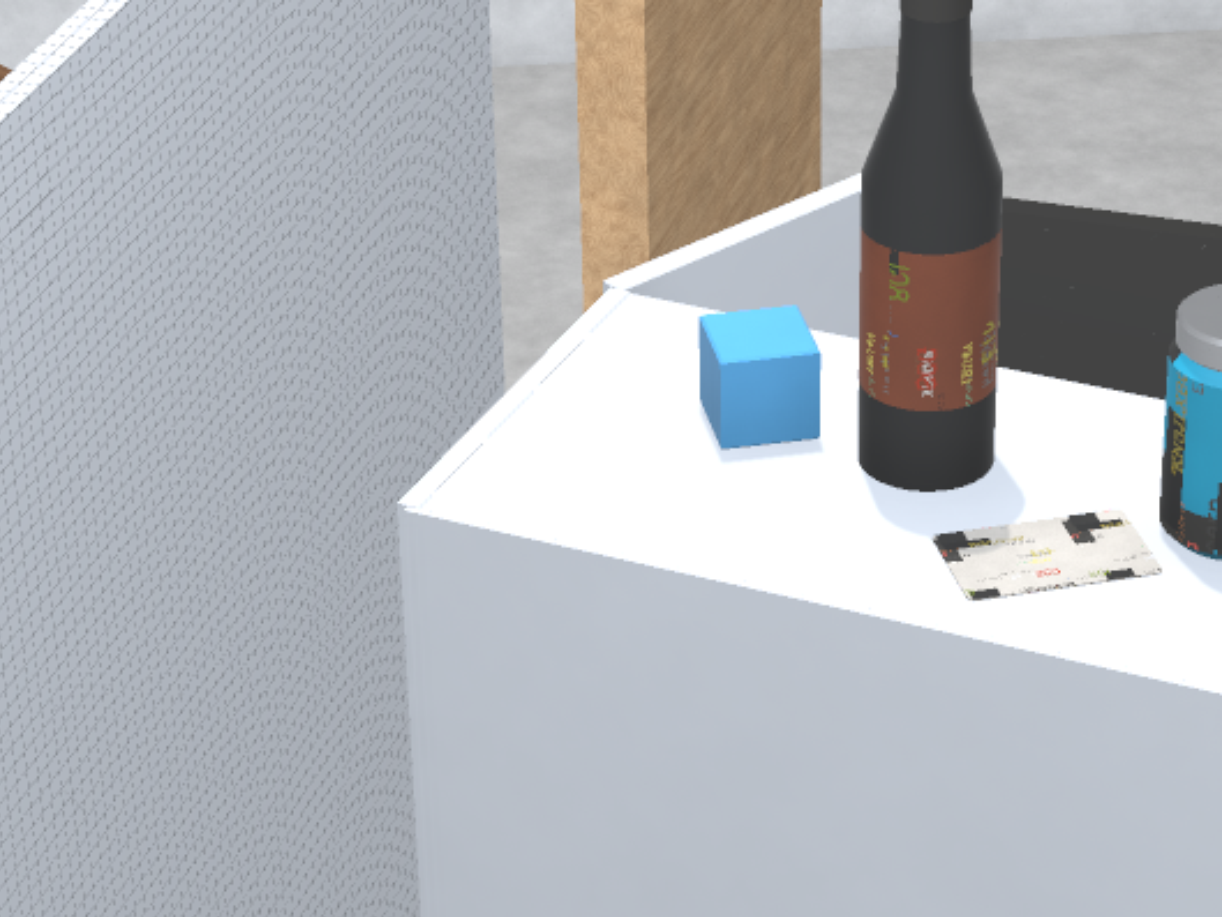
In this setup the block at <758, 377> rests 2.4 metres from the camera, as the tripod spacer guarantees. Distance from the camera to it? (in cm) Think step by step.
Depth ≈ 240.0 cm (given)
There's nothing to calculate: the depth is 240.0 cm.
